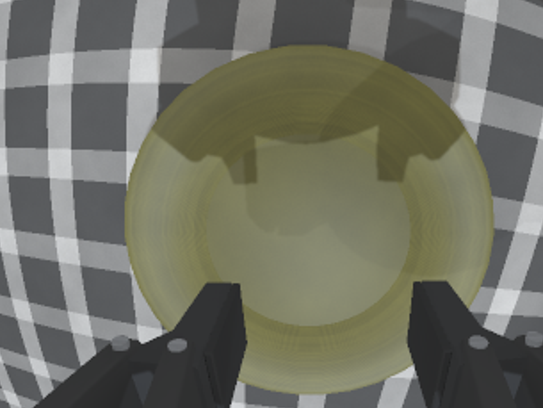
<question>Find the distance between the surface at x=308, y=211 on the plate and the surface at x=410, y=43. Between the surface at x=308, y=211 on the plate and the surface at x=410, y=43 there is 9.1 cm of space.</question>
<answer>9.1 cm</answer>
